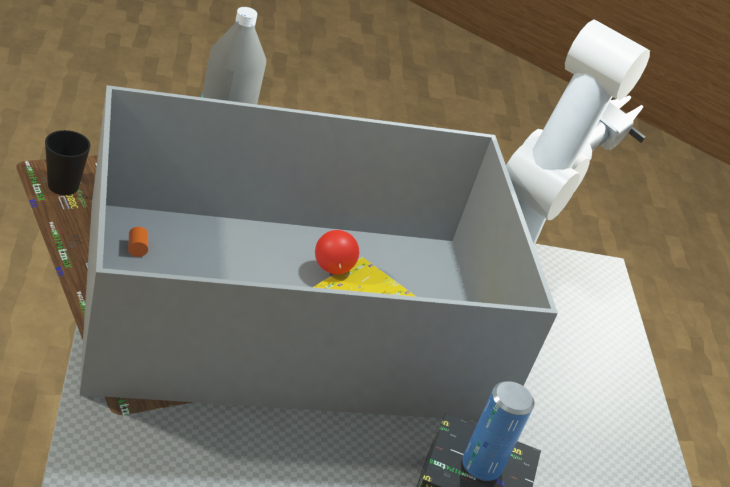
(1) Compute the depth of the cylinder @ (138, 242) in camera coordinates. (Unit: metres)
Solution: Somewhere near 1.78 m.
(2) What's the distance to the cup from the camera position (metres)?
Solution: Roughly 1.81 m from the viewpoint.
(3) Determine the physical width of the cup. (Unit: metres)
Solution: About 0.06 m across.
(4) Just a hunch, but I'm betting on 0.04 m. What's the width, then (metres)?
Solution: Approximately 0.06 m.
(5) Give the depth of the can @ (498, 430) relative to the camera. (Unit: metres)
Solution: The can @ (498, 430) sits about 1.44 m away.
